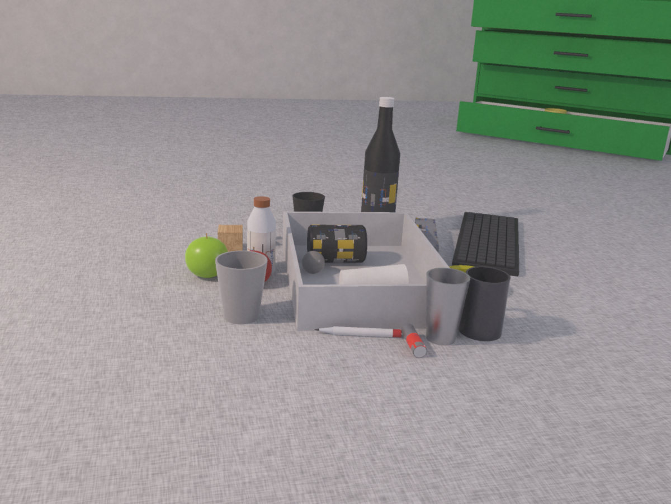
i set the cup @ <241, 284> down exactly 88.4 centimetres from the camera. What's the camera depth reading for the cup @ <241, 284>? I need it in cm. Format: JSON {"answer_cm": 88.4}
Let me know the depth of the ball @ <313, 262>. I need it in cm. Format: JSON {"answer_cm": 106.8}
